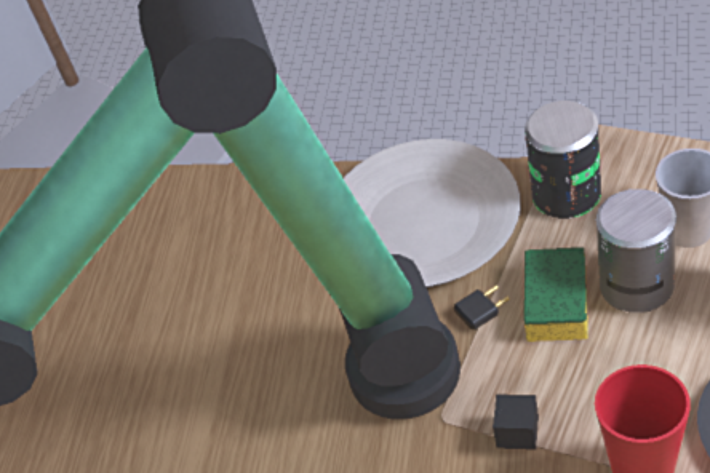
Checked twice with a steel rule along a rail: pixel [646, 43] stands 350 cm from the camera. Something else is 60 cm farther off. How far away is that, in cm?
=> 410 cm
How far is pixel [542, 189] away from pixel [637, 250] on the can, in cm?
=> 21.1 cm
